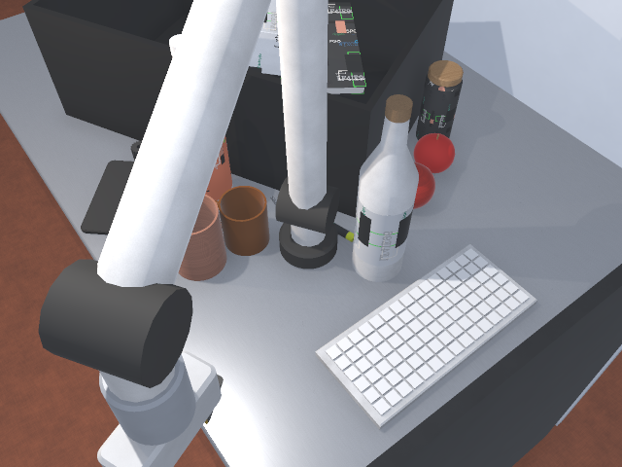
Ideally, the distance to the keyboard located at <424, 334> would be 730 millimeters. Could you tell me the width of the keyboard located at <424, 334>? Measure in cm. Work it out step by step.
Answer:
Distance ≈ 81.8 cm
Opposite edges: (398, 293), (457, 366)
Size in pixels = √((457 − 398)² + (366 − 293)²) = 94 px
Focal length ≈ 600 px
Actual size = distance × size in pixels ÷ focal length = 81.8 × 94 ÷ 600 = 12.8 cm
